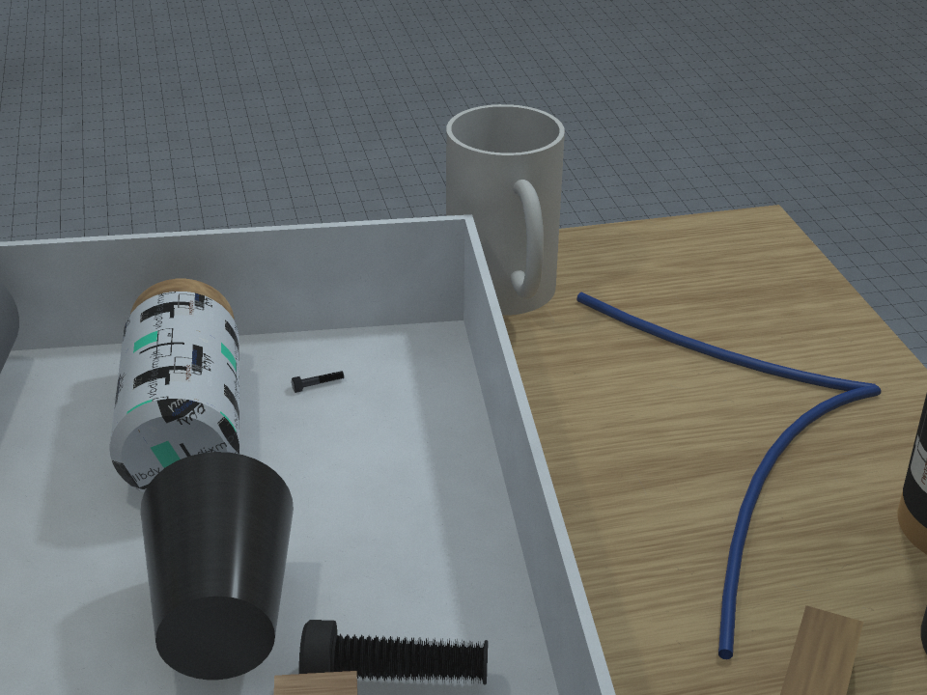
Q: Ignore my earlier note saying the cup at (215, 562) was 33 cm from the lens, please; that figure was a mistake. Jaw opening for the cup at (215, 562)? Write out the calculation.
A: Depth ≈ 60.2 cm
Edge pixels: (146, 555), (283, 575)
Apparent size = sqrt((283 - 146)^2 + (575 - 555)^2) = 138 px
Focal length ≈ 1360 px
Real size = depth * apparent size / focal length = 60.2 * 138 / 1360 = 6.1 cm
